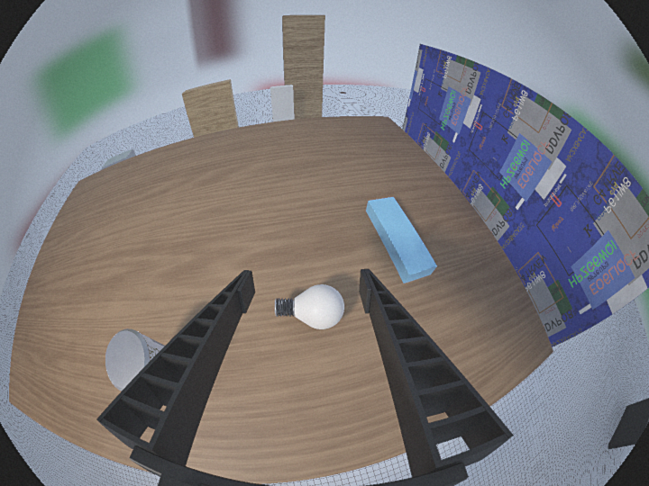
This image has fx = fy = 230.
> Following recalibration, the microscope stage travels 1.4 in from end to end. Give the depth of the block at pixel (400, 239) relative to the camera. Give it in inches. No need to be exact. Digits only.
14
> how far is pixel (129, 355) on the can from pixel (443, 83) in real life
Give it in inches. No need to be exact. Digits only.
36
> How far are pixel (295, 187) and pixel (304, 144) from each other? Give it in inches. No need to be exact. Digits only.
8
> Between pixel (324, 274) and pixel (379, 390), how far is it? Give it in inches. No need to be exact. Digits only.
8
